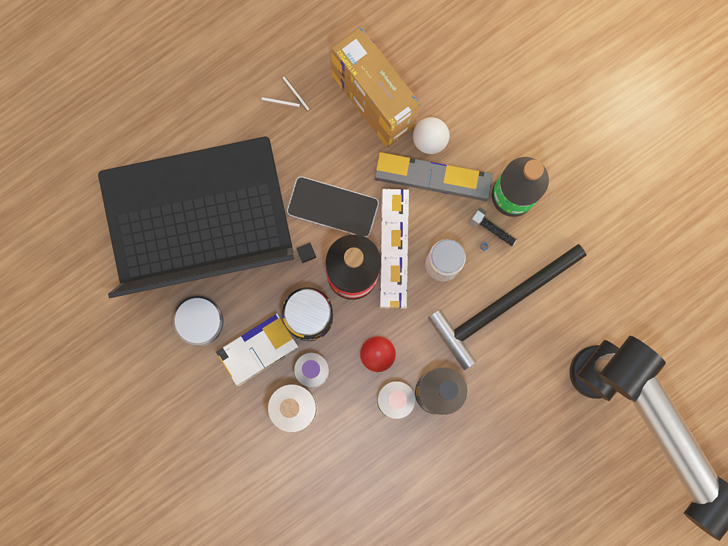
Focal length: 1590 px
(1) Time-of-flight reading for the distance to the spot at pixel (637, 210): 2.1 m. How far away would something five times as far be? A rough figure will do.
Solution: 10.5 m
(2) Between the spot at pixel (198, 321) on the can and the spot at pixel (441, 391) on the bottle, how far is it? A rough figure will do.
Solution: 0.4 m
